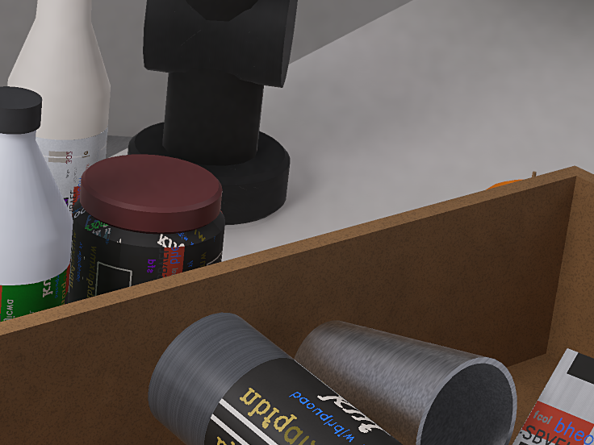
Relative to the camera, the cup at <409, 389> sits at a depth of 101.7 centimeters.
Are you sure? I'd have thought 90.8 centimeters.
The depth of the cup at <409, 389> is 101.7 centimeters.
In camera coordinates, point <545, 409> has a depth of 105.6 centimeters.
